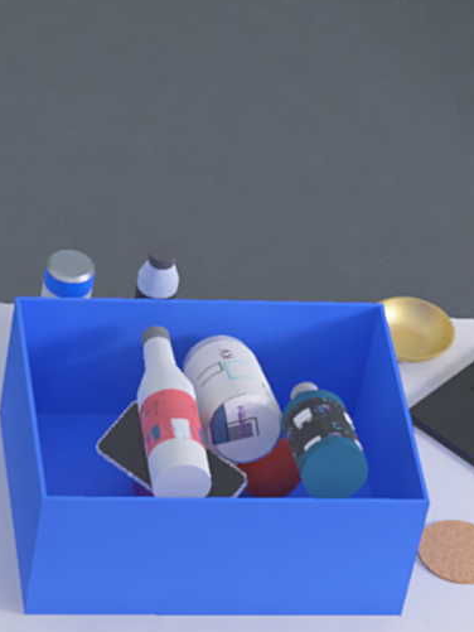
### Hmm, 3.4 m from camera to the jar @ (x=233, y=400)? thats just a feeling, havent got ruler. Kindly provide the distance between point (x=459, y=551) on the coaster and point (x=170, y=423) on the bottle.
Going straight from point (x=459, y=551) on the coaster to point (x=170, y=423) on the bottle covers 0.38 m.

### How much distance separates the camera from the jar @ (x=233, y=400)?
The distance between the lens and the jar @ (x=233, y=400) is 3.99 m.

